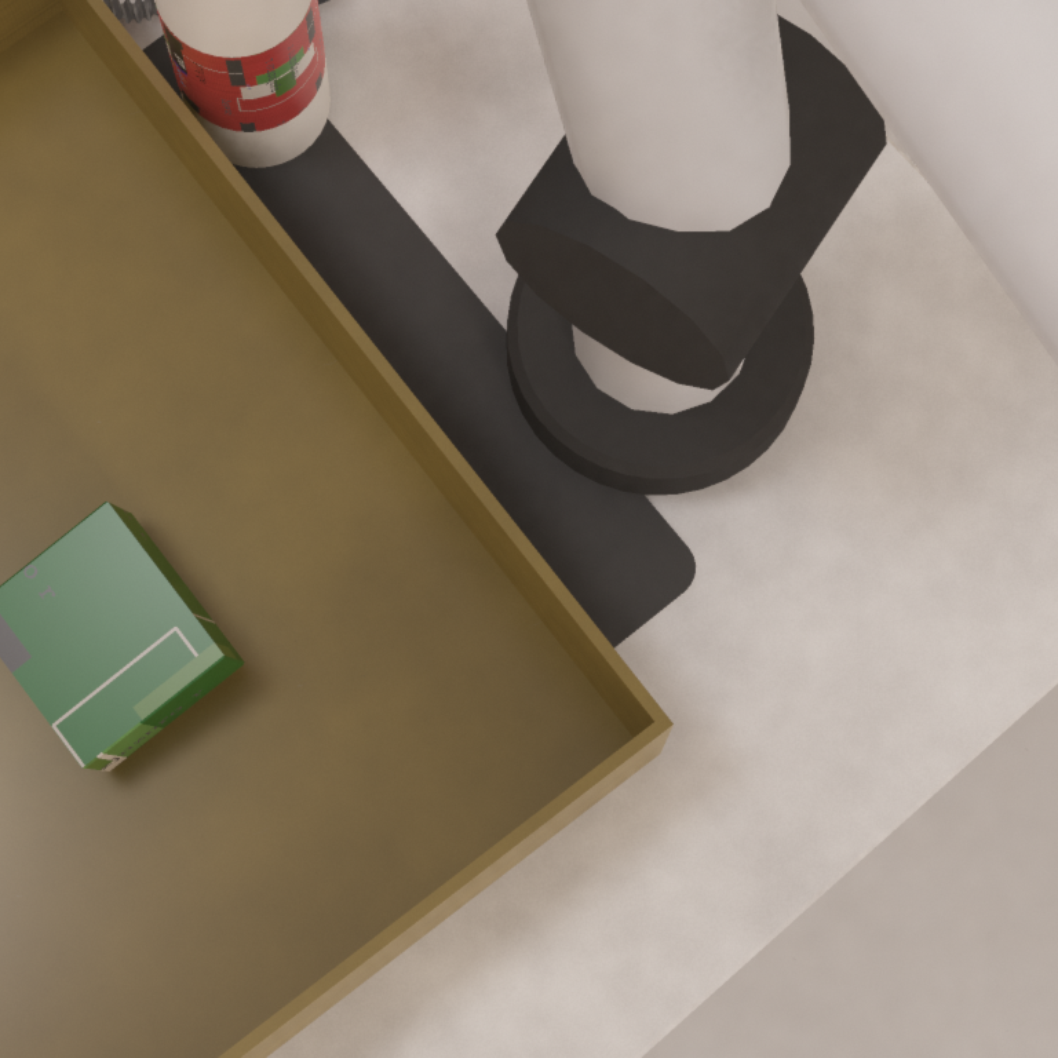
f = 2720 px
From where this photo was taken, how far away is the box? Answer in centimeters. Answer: 102.8 centimeters.
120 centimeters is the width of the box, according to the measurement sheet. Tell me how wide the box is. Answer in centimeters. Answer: That 120 centimeters doesn't fit this picture. I'd estimate 7.2 centimeters.
